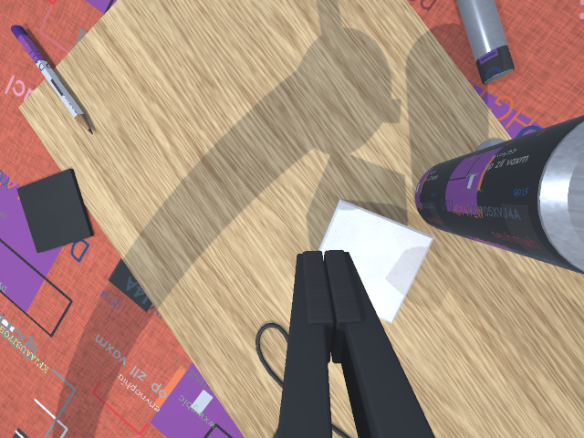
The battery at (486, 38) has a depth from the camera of 175 mm.
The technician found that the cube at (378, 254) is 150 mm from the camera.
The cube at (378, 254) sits 150 mm from the camera.
